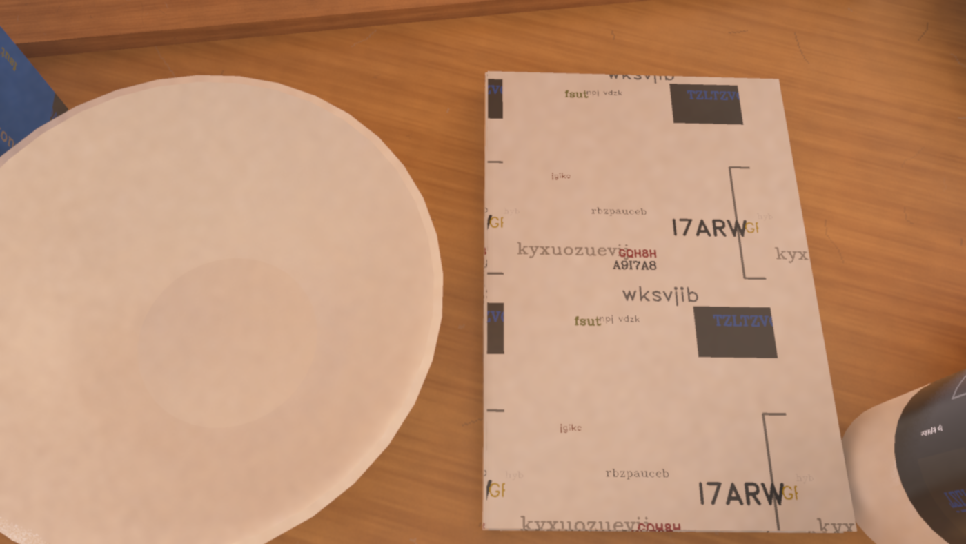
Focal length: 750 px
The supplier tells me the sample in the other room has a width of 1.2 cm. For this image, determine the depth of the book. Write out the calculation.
Physical span ≈ 13.2 cm
Edge pixels: (484, 301), (817, 302)
Span in the image = √((817 − 484)² + (302 − 301)²) = 333 px
Distance from the camera = focal length × physical span ÷ span in the image = 750 × 13.2 ÷ 333 = 29.7 cm
